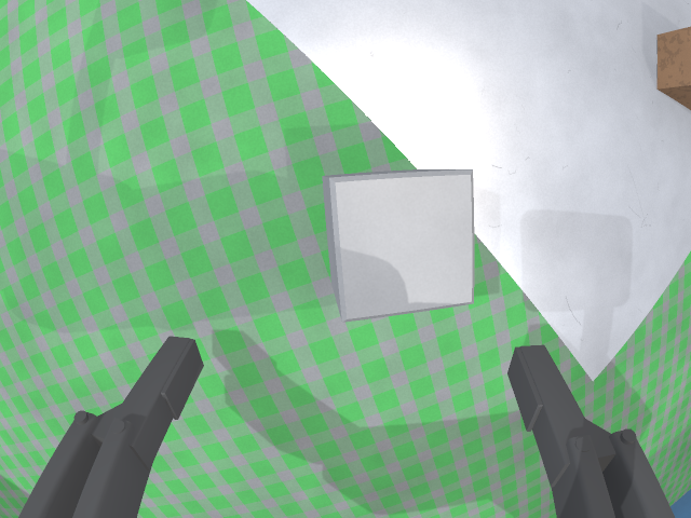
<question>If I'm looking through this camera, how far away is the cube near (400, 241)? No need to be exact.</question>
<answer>10 centimetres</answer>
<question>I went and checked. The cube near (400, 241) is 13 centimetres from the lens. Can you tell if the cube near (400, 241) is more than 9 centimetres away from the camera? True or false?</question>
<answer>true</answer>
